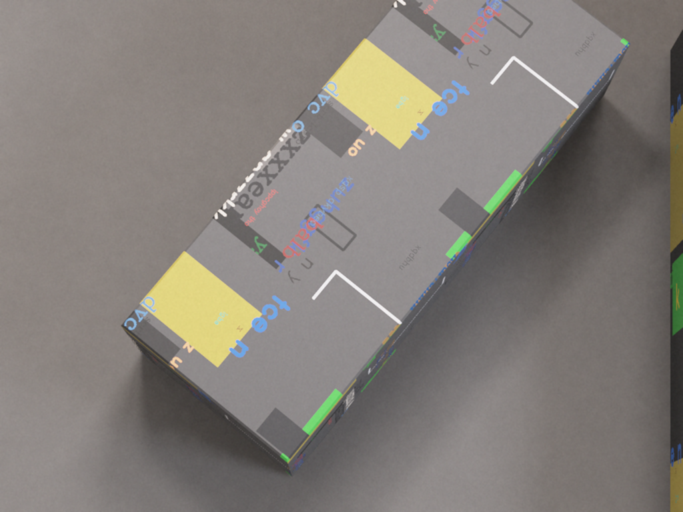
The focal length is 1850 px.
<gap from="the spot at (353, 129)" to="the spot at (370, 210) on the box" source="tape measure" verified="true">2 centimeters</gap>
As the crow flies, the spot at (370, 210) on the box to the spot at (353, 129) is 2 centimeters.
